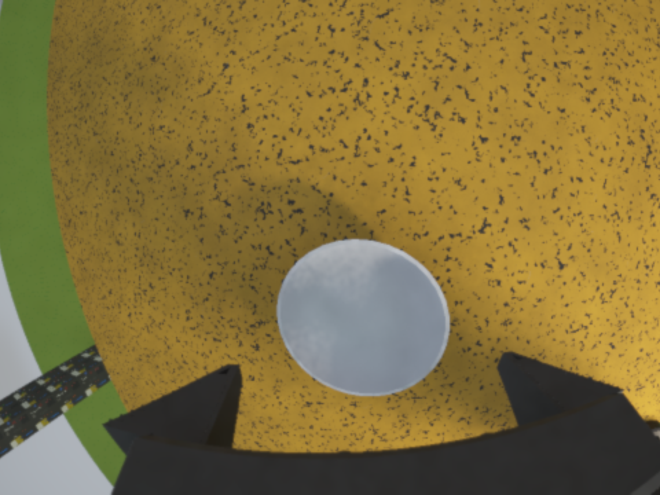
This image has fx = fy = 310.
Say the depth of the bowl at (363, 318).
27 cm
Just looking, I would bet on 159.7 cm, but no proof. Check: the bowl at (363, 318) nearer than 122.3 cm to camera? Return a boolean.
True
